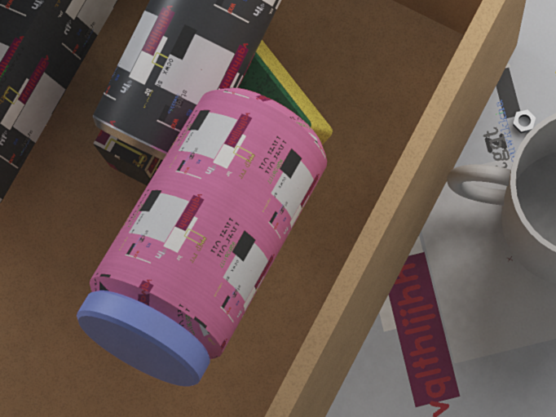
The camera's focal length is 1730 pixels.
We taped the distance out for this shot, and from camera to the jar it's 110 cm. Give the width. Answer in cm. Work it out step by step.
Distance from the camera = 110.0 cm (as stated)
Edge pixels: (140, 197), (267, 270)
Size in the image = sqrt((267 - 140)**2 + (270 - 197)**2) = 146 px
True size = distance from the camera * size in the image / focal length = 110.0 * 146 / 1730 = 9.3 cm
